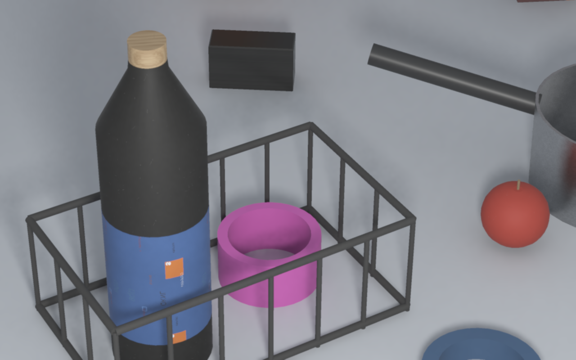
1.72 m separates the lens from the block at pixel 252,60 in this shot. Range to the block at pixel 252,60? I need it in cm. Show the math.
Distance = 172.0 cm (from the question)
So the depth is 172.0 cm.
